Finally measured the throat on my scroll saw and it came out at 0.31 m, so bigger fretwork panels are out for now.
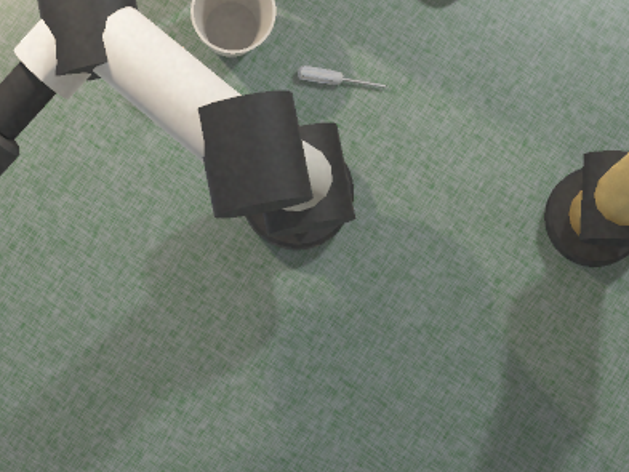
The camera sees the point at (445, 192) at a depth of 2.9 m.
